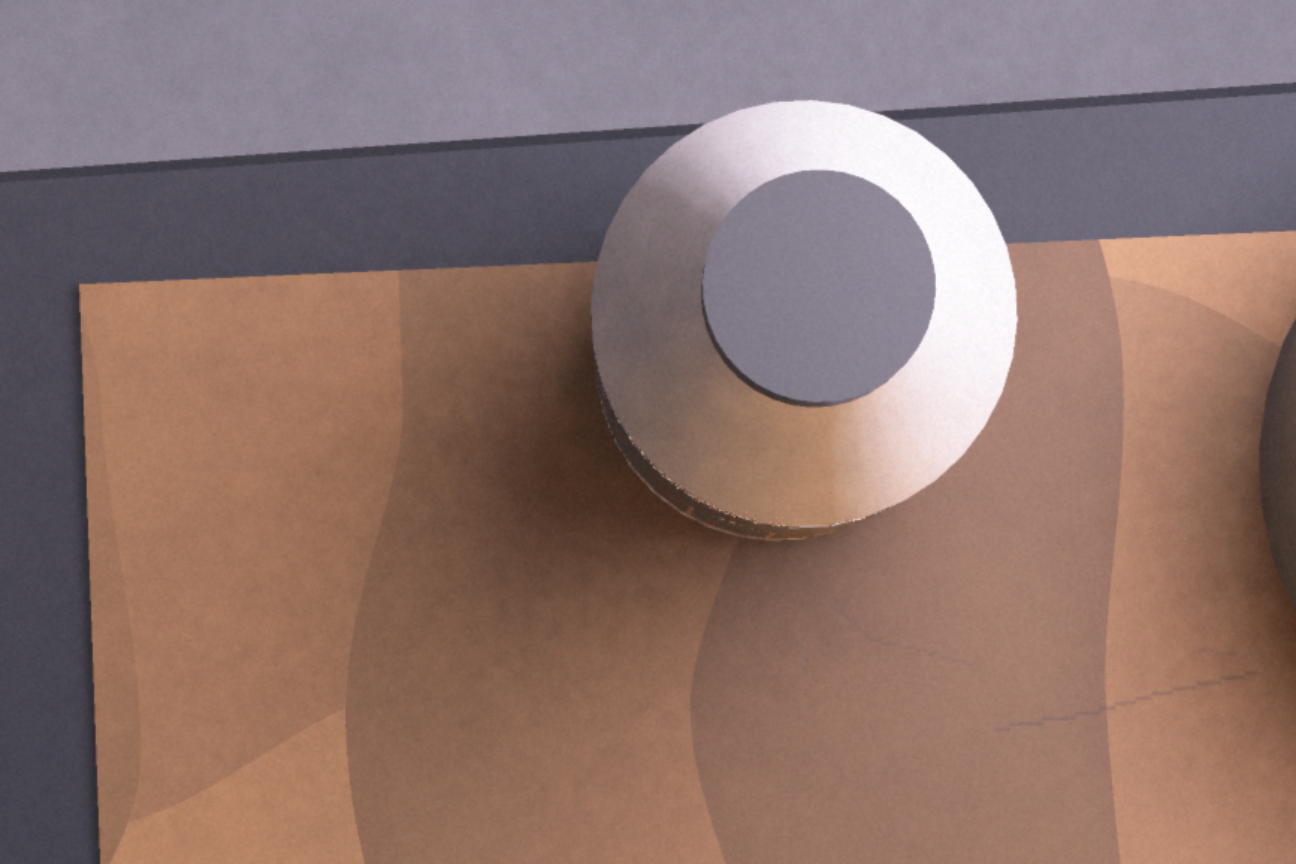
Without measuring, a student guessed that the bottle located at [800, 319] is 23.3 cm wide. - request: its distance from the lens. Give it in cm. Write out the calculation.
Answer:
Real span ≈ 6.0 cm
Endpoints: (600, 400), (997, 230)
Span in the image = √((997 − 600)² + (400 − 230)²) = 432 px
Focal length ≈ 4070 px
Distance from the camera = focal length × real span ÷ span in the image = 4070 × 6.0 ÷ 432 = 56.5 cm
